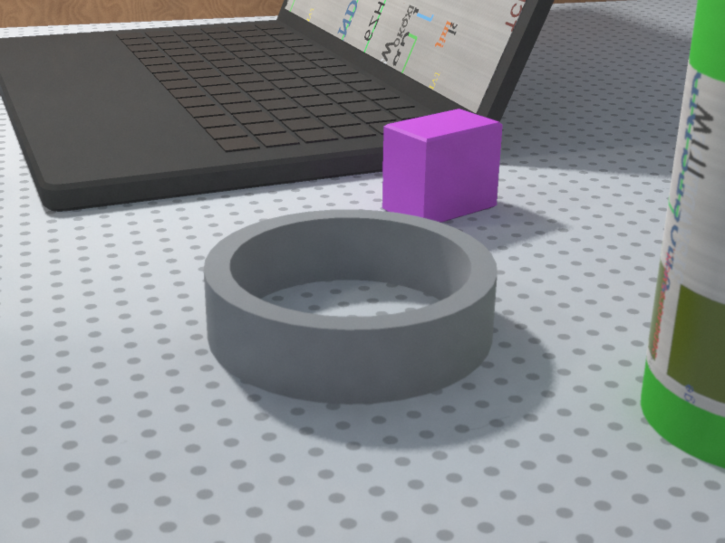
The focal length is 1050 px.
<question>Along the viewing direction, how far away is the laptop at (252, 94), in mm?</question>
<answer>553</answer>
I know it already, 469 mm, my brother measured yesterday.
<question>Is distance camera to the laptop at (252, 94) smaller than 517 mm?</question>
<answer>yes</answer>
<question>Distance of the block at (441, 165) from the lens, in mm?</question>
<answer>350</answer>
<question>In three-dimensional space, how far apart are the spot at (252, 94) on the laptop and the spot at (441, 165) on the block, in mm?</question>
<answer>148</answer>
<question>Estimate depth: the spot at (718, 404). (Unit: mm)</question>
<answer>226</answer>
